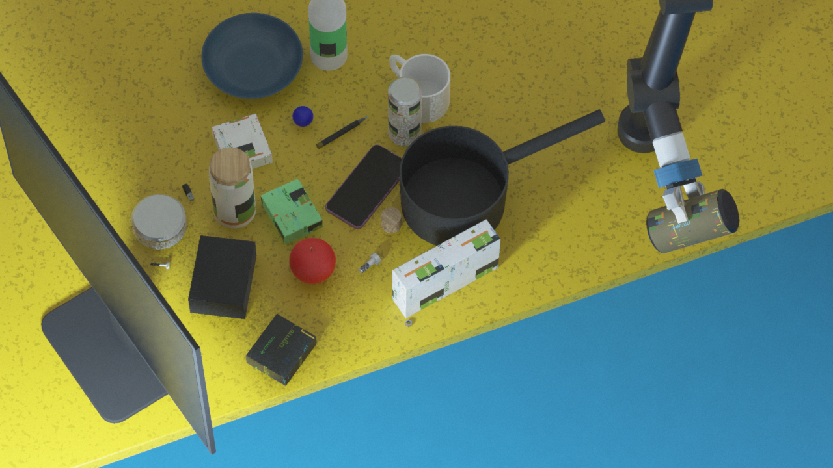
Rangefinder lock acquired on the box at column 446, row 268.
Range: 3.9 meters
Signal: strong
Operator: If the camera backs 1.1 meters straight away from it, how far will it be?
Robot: 5 meters
